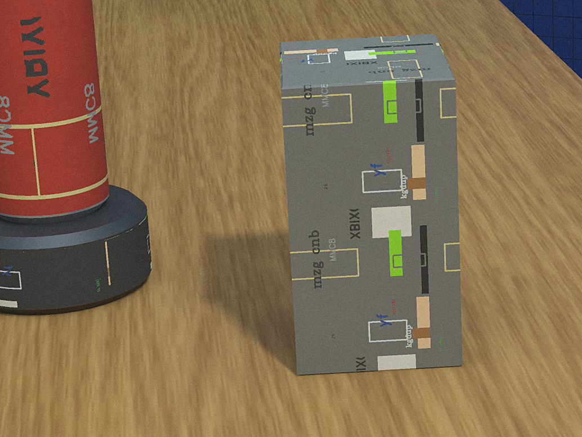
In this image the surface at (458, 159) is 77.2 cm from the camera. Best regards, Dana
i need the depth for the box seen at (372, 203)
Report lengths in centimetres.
About 53.9 cm
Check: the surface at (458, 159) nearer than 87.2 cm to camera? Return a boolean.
True
